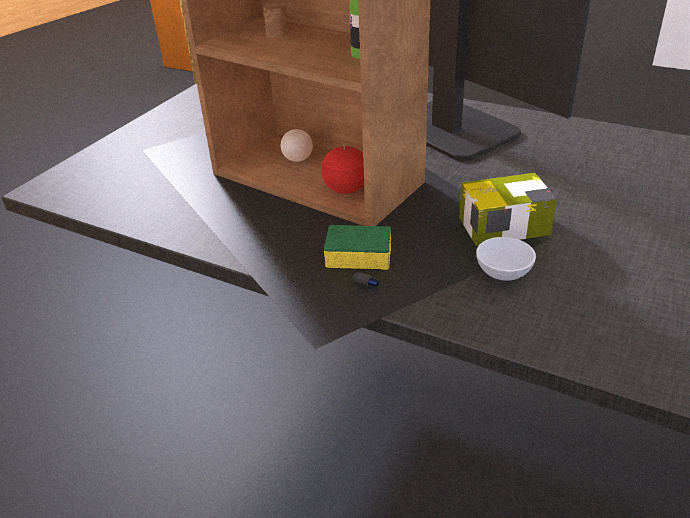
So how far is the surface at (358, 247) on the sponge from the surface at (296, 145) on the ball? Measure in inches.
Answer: 11.9 inches
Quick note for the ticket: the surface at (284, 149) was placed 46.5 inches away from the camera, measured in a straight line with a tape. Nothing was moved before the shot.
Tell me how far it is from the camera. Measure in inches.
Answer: 46.5 inches
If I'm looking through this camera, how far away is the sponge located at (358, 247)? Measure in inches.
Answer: 37.5 inches
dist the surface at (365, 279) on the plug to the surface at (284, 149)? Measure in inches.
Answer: 14.1 inches
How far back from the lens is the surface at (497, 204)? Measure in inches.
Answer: 38.2 inches
